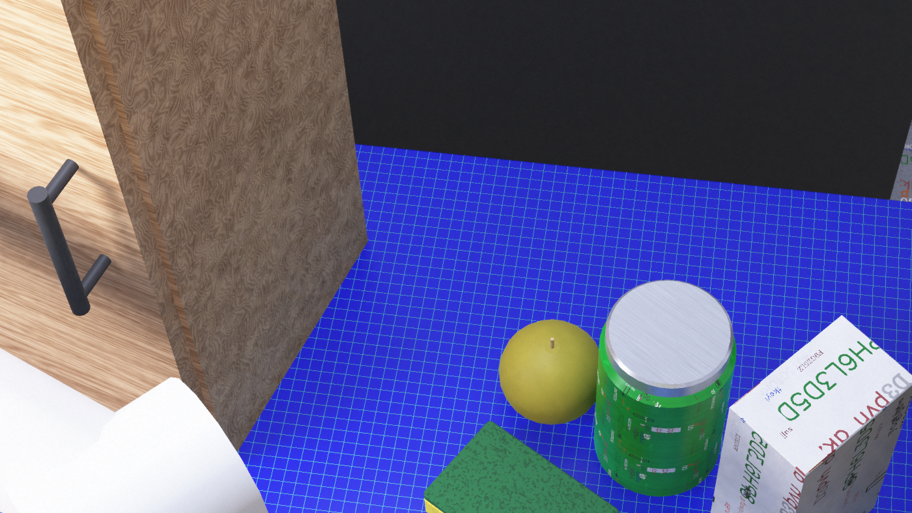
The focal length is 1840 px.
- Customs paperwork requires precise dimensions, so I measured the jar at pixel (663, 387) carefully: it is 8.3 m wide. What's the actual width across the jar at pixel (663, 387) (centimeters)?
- That 8.3 m doesn't fit this picture. I'd estimate 8.3 cm.
